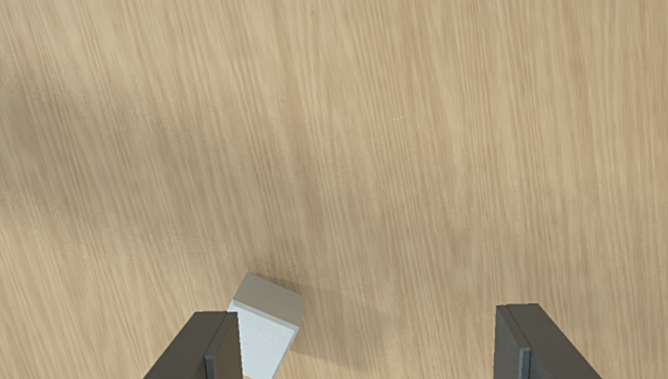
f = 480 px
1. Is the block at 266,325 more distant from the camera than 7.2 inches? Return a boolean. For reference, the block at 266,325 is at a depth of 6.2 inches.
false
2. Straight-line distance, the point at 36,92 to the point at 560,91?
6.9 inches
